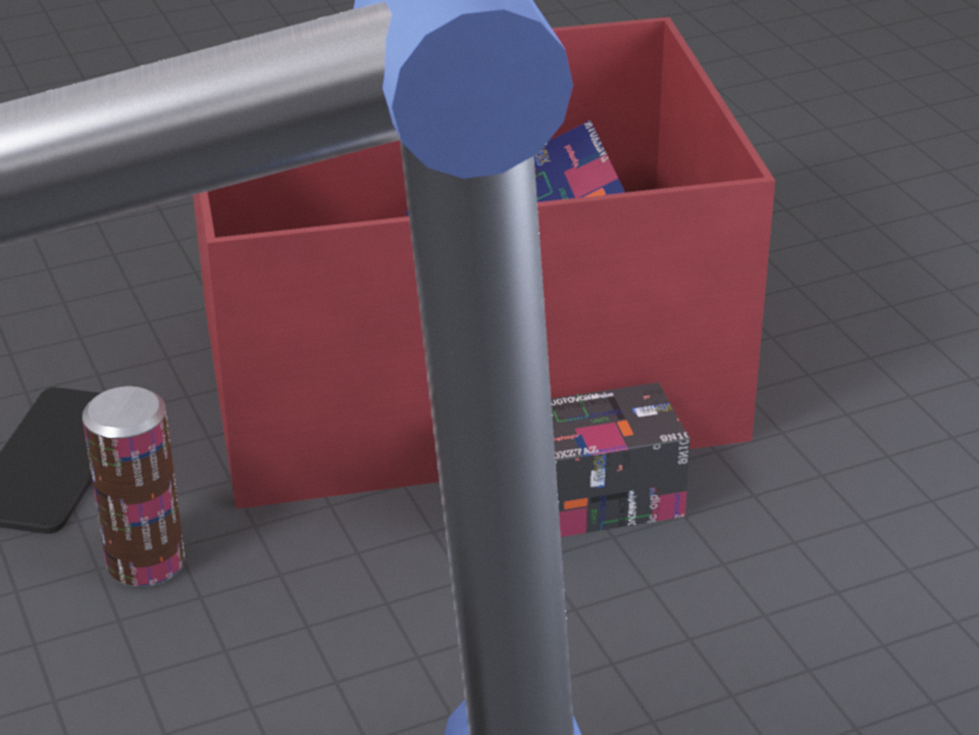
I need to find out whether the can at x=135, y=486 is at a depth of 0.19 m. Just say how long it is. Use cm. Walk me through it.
Depth ≈ 127.7 cm
Edge pixels: (120, 387), (147, 586)
Apparent size = √((147 - 120)² + (586 - 387)²) = 201 px
Focal length ≈ 1940 px
Real size = depth · apparent size / focal length = 127.7 · 201 / 1940 = 13.2 cm
